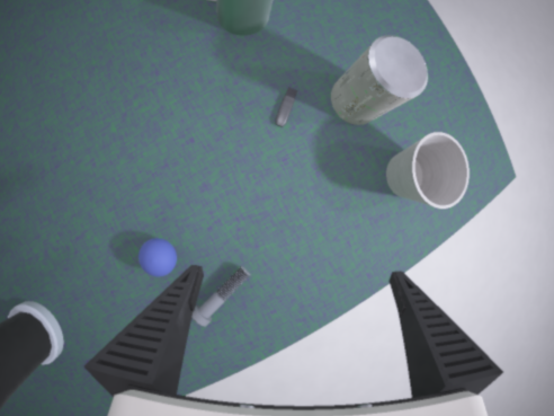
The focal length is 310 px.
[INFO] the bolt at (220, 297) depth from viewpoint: 0.331 metres
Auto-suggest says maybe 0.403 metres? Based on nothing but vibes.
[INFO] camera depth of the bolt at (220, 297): 0.331 metres
